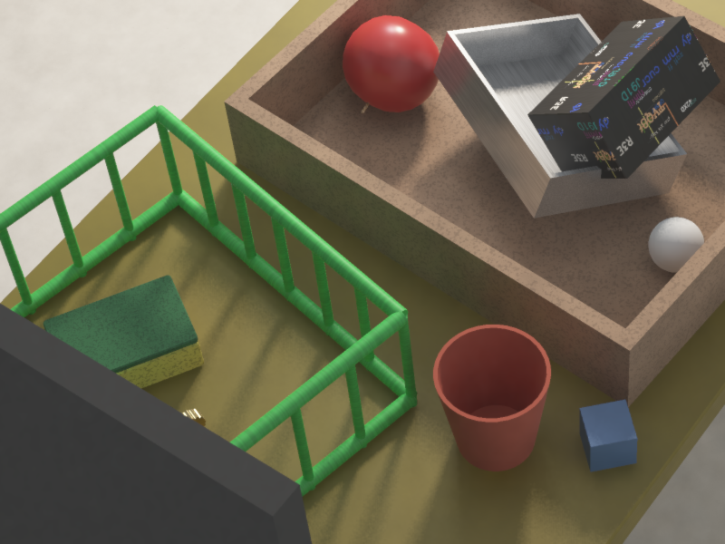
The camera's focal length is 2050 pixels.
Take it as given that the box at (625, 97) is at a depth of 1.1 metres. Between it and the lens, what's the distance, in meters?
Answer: 1.1
